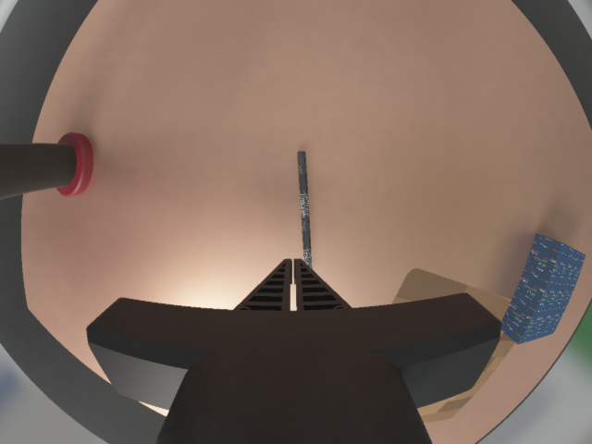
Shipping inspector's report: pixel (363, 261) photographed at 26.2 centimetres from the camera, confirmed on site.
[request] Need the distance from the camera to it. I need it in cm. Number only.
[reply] 26.2
